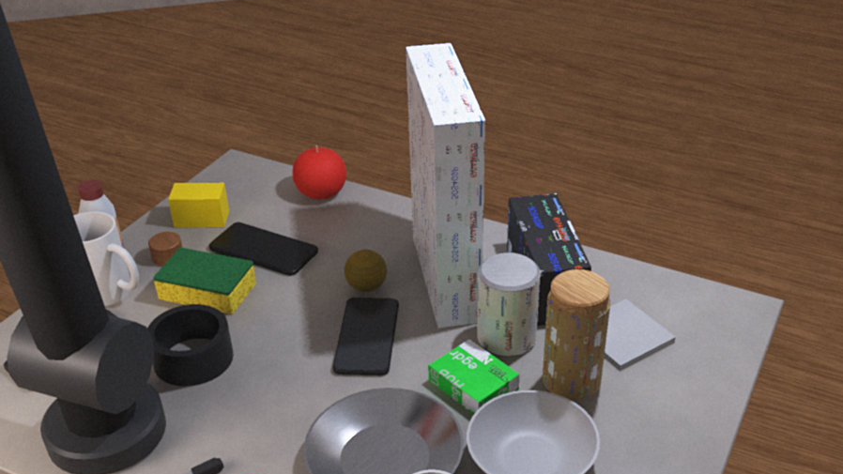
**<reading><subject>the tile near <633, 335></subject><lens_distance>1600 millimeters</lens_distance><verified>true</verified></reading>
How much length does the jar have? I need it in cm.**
20.2cm

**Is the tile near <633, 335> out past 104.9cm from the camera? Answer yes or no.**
yes

